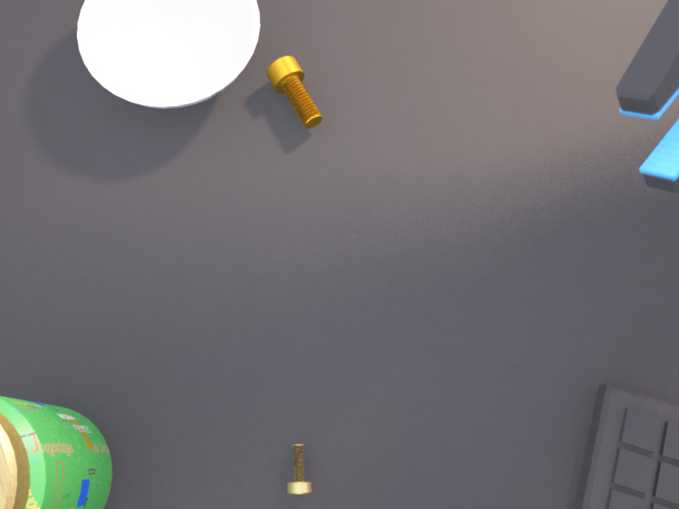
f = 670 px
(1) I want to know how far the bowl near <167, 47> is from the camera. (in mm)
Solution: 383 millimeters
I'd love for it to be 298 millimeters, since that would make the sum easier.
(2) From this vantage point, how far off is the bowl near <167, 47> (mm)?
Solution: 383 millimeters
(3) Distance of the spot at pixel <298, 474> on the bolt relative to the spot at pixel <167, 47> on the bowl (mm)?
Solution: 248 millimeters
